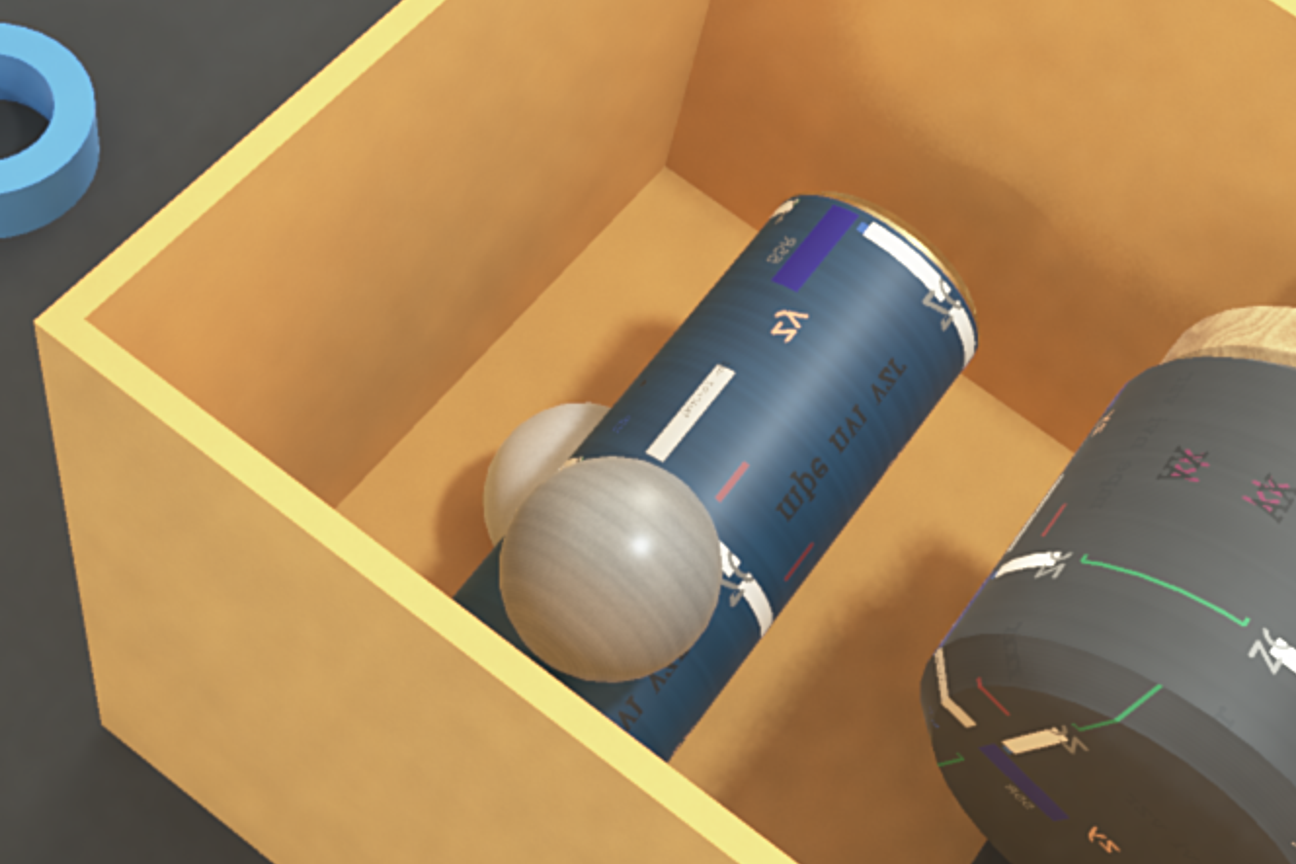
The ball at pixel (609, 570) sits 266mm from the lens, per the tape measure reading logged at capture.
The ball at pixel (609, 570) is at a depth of 266mm.
